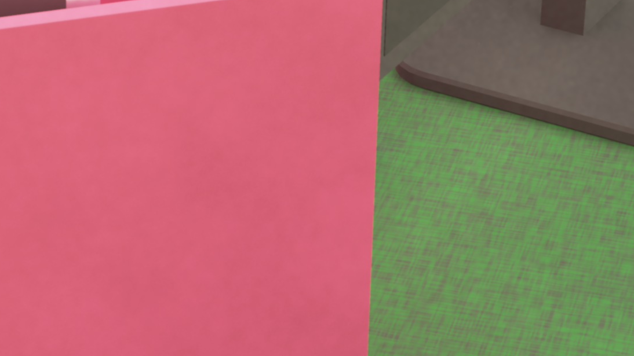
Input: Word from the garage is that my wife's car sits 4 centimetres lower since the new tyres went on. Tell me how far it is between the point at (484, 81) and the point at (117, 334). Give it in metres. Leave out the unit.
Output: 0.393
